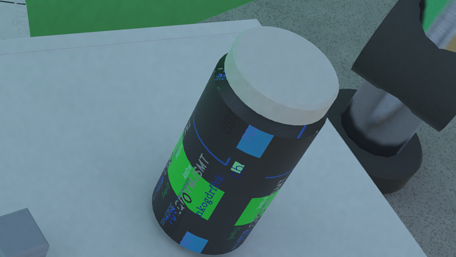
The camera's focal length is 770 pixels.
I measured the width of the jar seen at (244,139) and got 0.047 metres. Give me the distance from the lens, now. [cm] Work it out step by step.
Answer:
Real size ≈ 4.7 cm, as given
Endpoints: (191, 115), (294, 168)
Size in the image = √((294 − 191)² + (168 − 115)²) = 116 px
Distance = focal length × real size ÷ size in the image = 770 × 4.7 ÷ 116 = 31.2 cm
